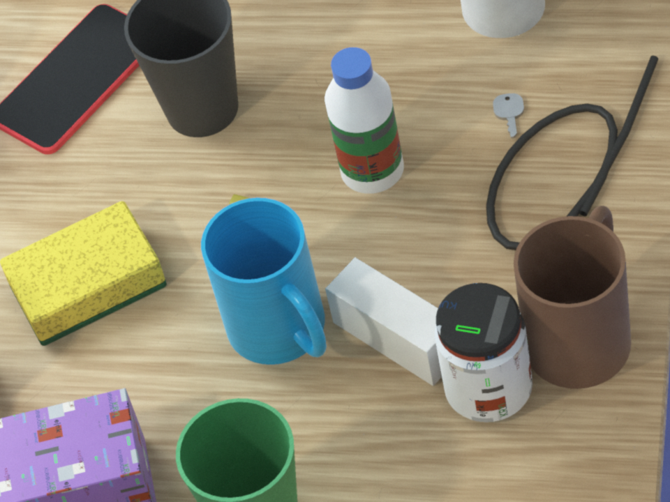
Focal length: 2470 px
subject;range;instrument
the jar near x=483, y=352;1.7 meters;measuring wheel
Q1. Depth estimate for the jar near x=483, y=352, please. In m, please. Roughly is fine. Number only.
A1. 1.7

